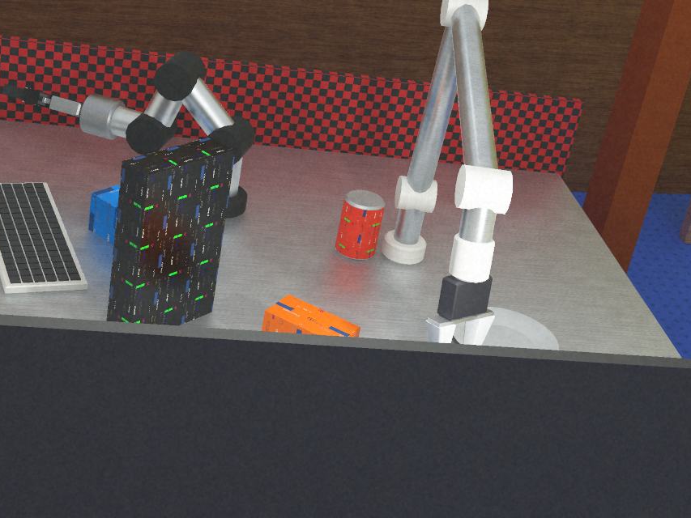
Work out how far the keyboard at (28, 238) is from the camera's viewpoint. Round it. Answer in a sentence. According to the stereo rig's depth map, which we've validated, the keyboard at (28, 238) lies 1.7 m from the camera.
Seen from the camera, the keyboard at (28, 238) lies at a depth of 1.7 m.
